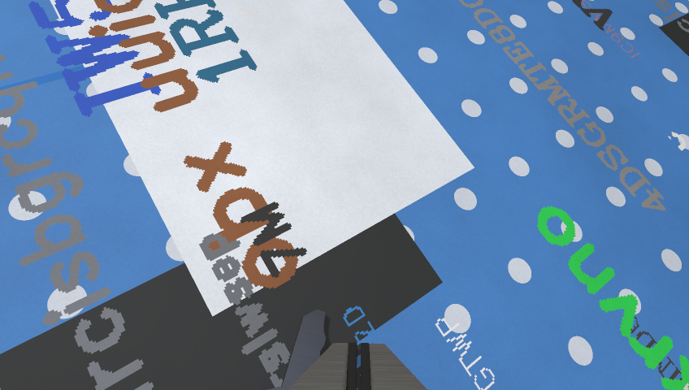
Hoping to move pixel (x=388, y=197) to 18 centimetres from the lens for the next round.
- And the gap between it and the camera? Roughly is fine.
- About 14 centimetres.
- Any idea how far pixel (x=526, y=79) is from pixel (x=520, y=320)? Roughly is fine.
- About 11 centimetres.
